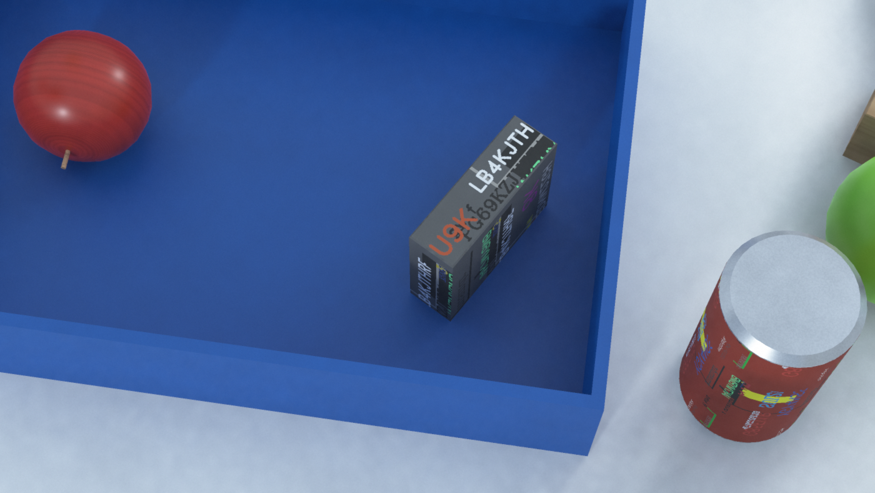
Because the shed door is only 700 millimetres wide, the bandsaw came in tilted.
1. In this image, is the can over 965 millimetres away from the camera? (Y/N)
N.
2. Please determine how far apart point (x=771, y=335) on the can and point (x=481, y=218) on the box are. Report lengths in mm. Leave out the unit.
155
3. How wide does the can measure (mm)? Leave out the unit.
65
